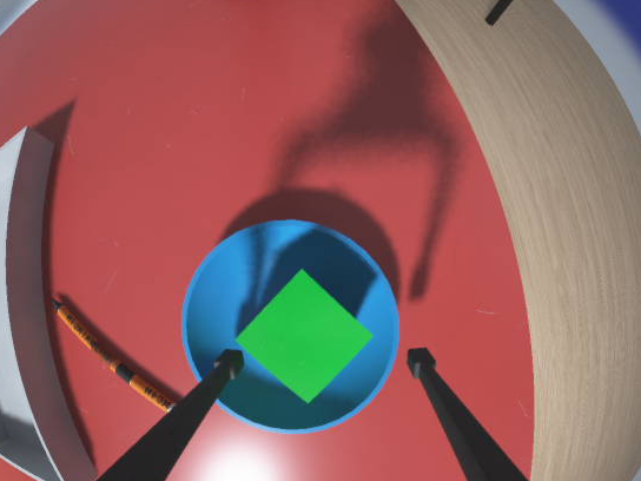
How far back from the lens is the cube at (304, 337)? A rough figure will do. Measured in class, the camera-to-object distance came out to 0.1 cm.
0.1 cm can't be right. It looks like about 0.1 m.
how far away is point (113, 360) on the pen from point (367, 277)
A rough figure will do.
~0.17 m
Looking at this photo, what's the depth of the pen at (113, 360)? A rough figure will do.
I'd say 0.13 m.
